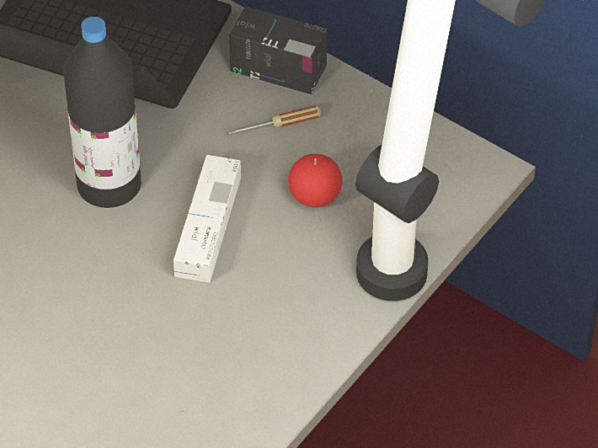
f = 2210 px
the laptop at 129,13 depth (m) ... 3.19
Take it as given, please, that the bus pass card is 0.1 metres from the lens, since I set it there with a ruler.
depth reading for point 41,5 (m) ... 3.2
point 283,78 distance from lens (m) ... 3.11
